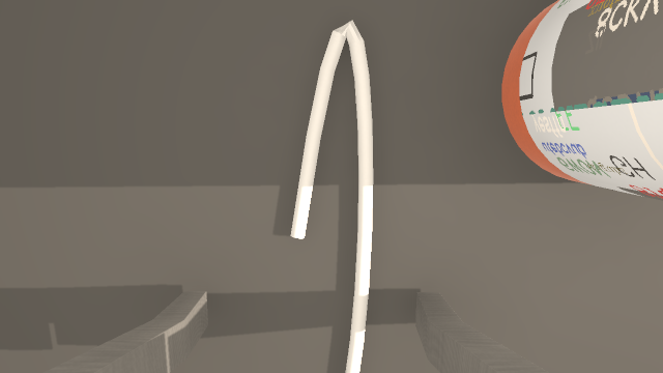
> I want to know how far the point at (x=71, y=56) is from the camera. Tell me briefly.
Depth: 14 centimetres.
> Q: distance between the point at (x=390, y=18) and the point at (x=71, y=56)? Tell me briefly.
About 11 centimetres.
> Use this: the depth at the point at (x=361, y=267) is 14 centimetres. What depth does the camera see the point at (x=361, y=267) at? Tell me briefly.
According to the information above, 14 centimetres.
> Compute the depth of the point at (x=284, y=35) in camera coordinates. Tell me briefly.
14 centimetres from the camera.
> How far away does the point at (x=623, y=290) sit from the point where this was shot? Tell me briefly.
Depth: 14 centimetres.
